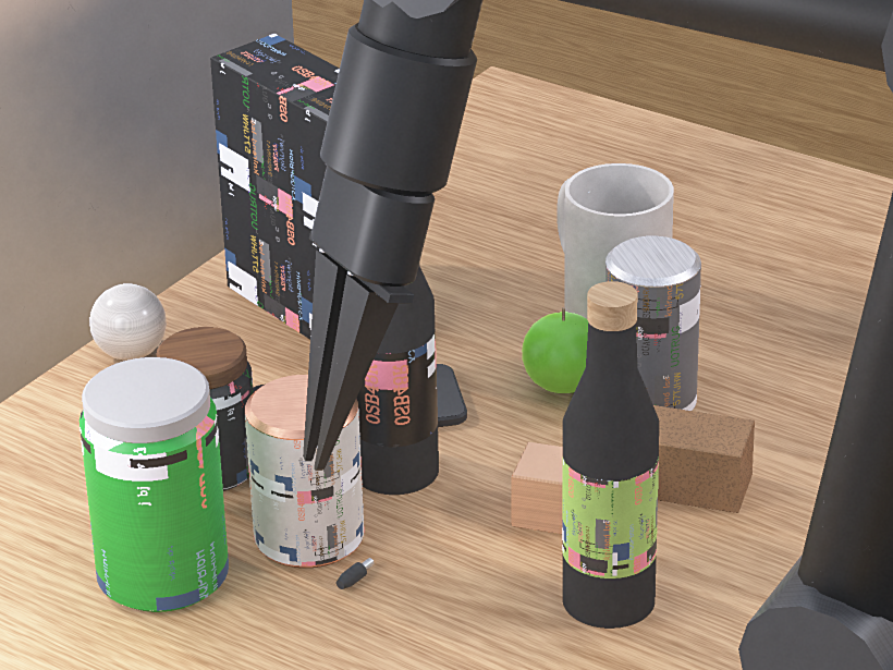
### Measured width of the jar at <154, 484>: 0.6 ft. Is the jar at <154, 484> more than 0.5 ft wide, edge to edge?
yep

